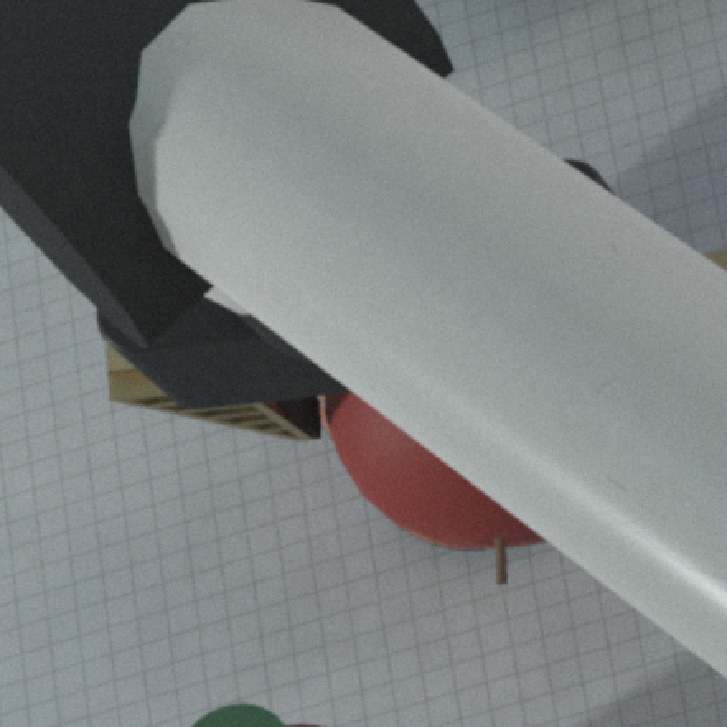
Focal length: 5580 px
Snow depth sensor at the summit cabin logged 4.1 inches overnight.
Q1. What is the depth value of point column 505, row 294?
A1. Roughly 36.3 inches.

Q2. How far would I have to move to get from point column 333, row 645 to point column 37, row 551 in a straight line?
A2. Around 3.8 inches, point to point.

